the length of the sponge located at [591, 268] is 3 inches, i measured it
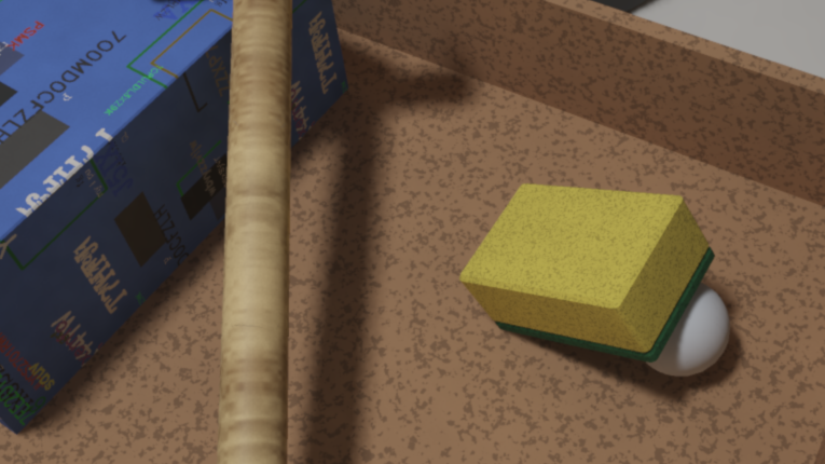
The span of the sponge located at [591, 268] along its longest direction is 3 inches.
